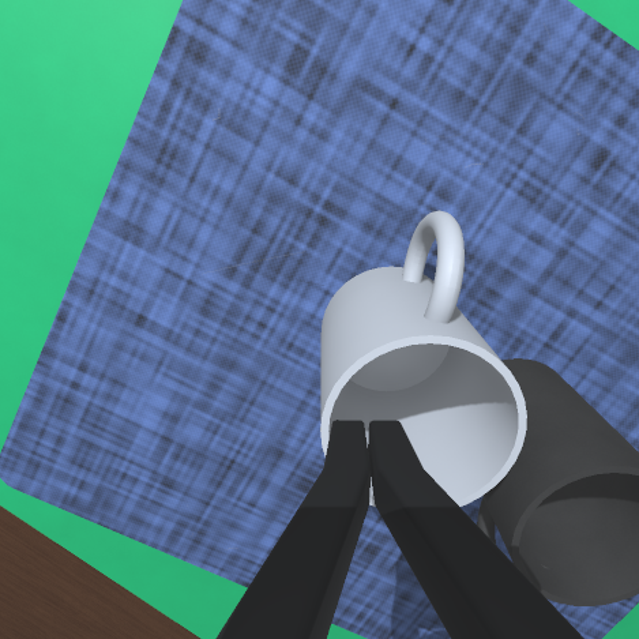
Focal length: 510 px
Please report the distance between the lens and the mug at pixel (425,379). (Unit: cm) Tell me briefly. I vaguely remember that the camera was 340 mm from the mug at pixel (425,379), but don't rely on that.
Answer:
Looks like 28.9 cm.
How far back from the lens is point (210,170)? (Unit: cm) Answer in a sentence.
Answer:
The depth is 25.7 cm.
